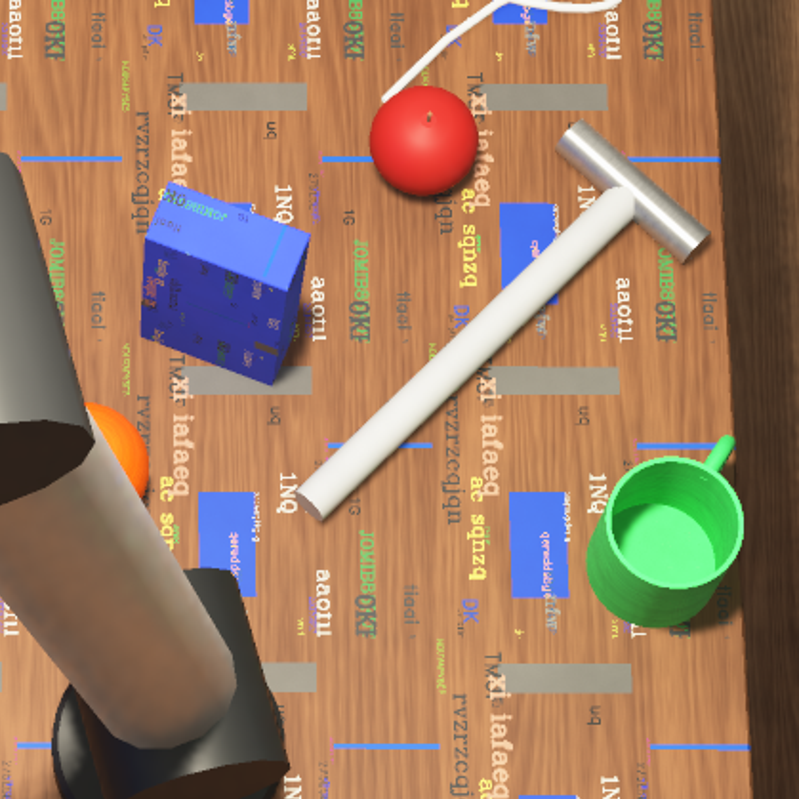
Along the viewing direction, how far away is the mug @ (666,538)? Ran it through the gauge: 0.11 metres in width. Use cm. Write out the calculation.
Actual span = 11.0 cm (your figure)
Edges: (610, 495), (733, 556)
Apparent span = sqrt((733 - 610)^2 + (556 - 495)^2) = 137 px
Focal length ≈ 3650 px
Distance from the camera = focal length * actual span / apparent span = 3650 * 11.0 / 137 = 293.1 cm
